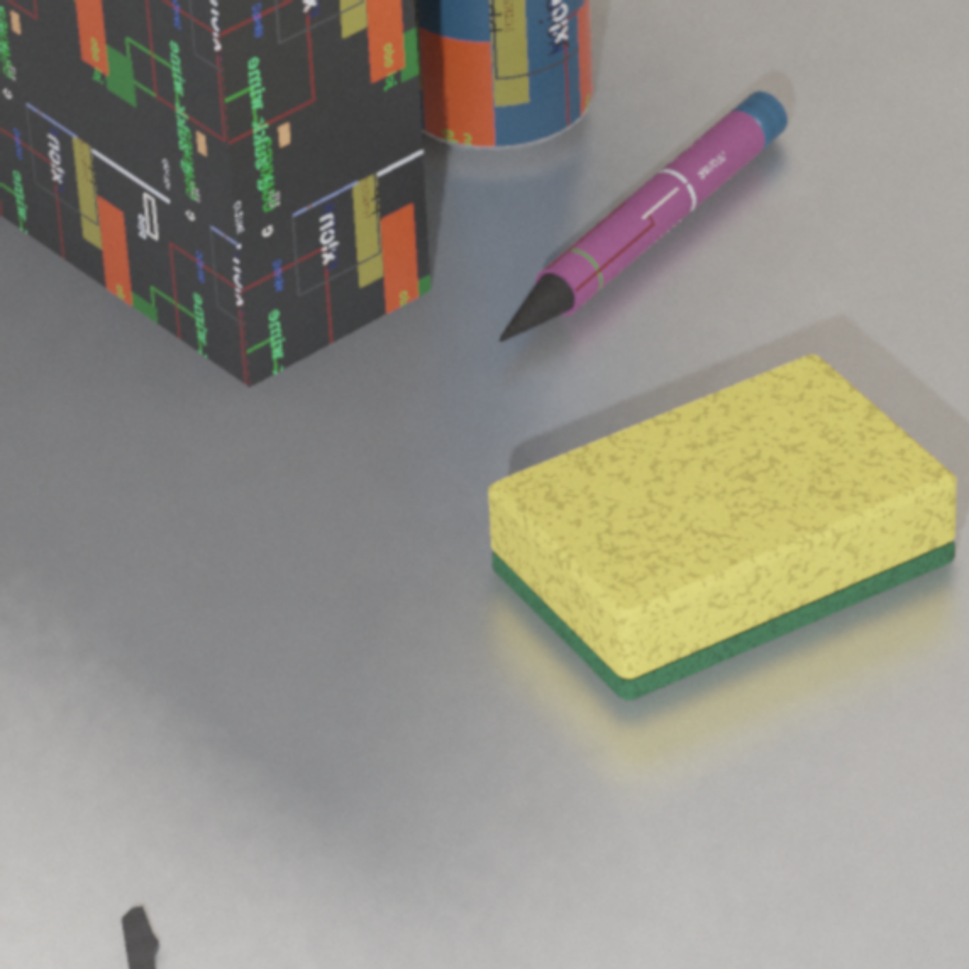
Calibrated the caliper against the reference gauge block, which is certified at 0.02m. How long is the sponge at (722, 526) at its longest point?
About 0.1m
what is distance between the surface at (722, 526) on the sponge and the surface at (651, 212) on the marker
About 0.15m
